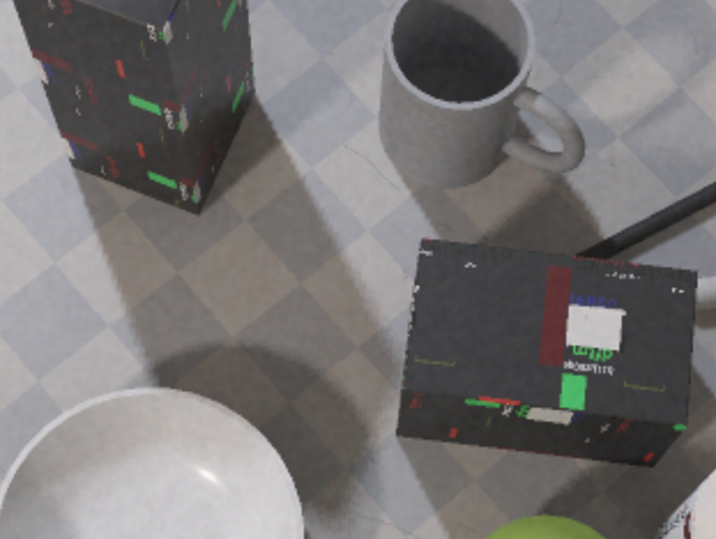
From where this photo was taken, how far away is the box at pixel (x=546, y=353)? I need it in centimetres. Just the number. 74.5
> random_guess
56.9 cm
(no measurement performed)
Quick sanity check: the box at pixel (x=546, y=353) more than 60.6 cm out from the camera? yes
